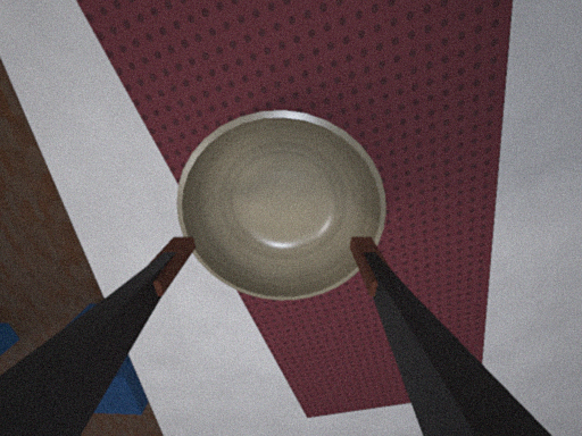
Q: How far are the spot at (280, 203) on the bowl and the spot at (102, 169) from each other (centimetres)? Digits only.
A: 12.7
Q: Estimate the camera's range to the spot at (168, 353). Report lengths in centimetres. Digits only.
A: 24.8
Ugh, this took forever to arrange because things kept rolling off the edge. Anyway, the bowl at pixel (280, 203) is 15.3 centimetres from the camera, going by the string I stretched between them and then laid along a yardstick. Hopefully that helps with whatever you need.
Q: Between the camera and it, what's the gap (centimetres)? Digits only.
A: 15.3
